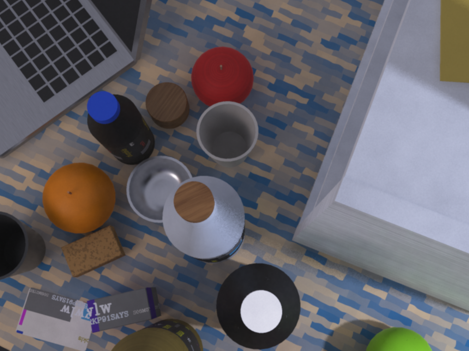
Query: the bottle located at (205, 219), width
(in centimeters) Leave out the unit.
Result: 7.4
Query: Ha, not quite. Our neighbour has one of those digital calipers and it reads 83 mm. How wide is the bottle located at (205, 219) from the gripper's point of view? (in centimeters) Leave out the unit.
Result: 8.3
